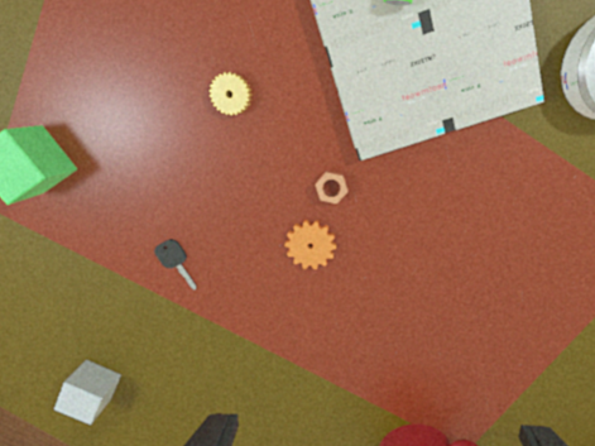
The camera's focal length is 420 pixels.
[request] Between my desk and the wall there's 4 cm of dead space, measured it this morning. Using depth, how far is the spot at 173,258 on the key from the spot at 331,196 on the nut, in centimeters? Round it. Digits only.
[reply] 17
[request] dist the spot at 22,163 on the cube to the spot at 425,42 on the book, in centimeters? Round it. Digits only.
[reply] 34
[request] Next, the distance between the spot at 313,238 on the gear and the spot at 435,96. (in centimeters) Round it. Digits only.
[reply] 16
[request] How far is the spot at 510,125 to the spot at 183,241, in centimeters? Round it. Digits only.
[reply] 32
